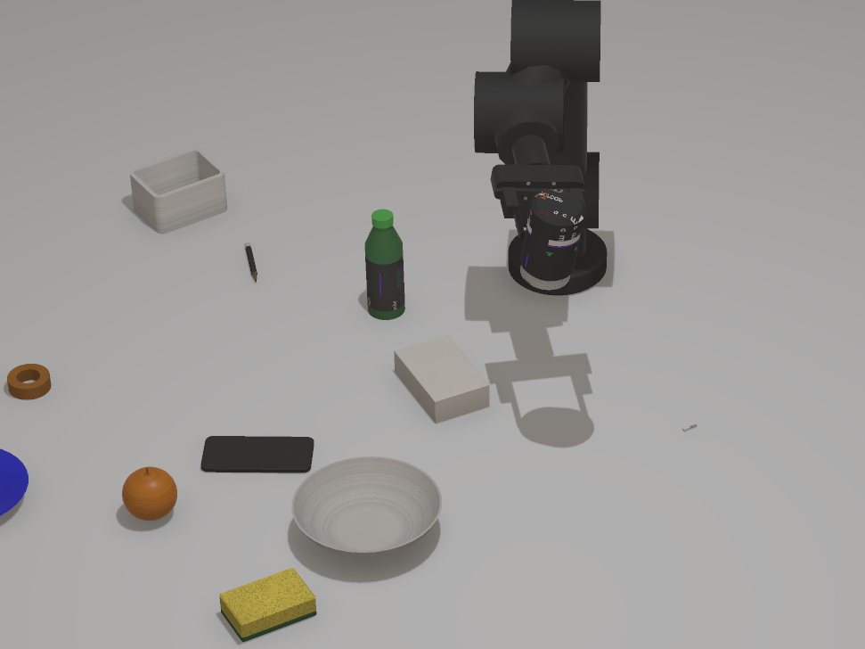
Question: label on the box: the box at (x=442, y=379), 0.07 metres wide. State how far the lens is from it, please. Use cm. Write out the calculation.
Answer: Physical size = 7.0 cm (as stated)
Endpoints: (416, 399), (467, 358)
Size in pixels = √((467 − 416)² + (399 − 358)²) = 65 px
Focal length ≈ 2800 px
Depth = focal length × physical size ÷ size in pixels = 2800 × 7.0 ÷ 65 = 301.5 cm
